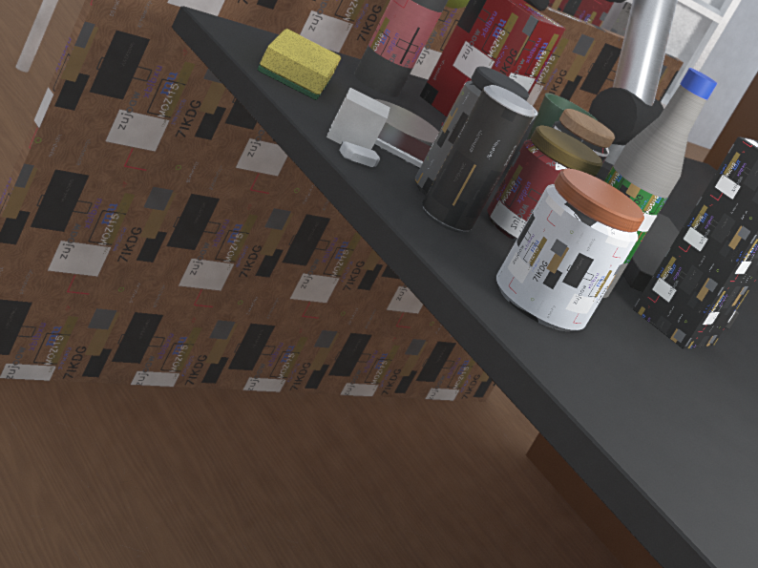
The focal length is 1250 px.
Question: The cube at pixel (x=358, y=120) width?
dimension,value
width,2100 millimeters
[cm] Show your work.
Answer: 2100 millimeters can't be right, so I'll go by the picture.
Distance ≈ 122.3 cm
Opposite edges: (337, 112), (379, 133)
Size in pixels = √((379 − 337)² + (133 − 112)²) = 47 px
Real size = distance × size in pixels / focal length = 122.3 × 47 / 1250 = 4.6 cm
